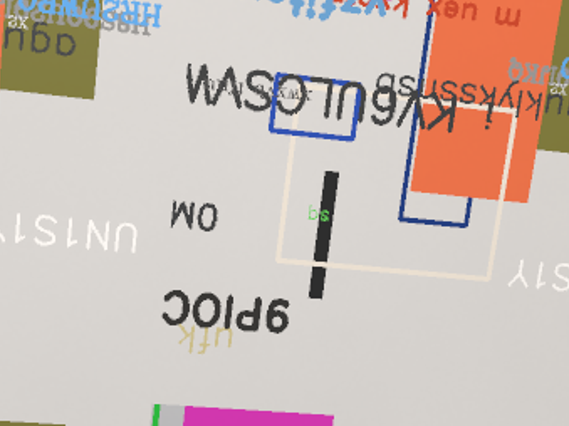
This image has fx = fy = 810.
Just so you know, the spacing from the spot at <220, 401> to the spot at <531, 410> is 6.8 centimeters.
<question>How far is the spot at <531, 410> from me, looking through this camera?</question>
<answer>18 centimeters</answer>
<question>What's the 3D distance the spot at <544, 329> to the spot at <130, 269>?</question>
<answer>8.9 centimeters</answer>
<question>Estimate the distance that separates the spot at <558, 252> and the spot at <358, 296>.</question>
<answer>4.4 centimeters</answer>
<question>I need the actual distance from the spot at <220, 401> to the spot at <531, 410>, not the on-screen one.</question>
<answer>6.8 centimeters</answer>
